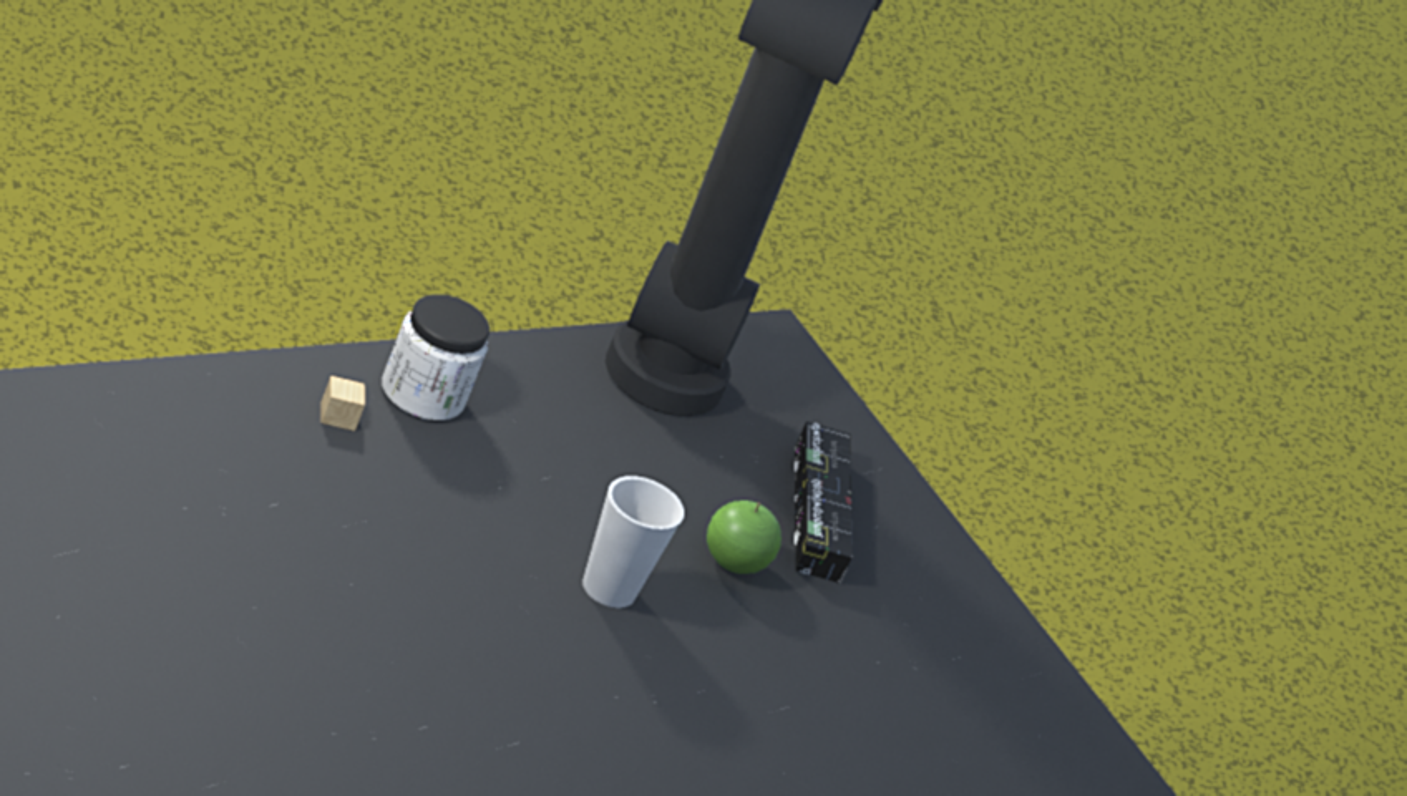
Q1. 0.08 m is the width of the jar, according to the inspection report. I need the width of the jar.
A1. 0.08 m

